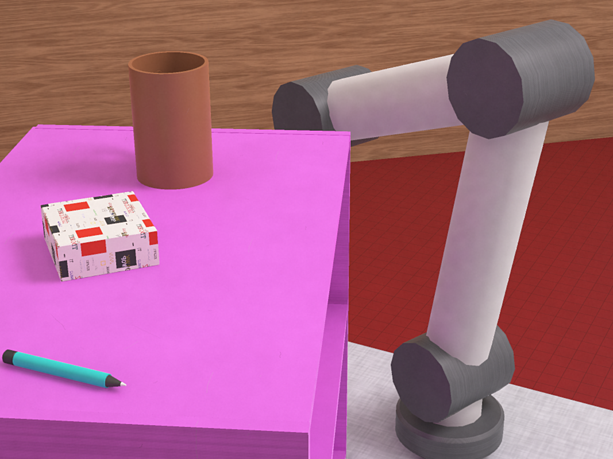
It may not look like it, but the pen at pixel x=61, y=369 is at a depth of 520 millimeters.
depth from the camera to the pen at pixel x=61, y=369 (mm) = 520
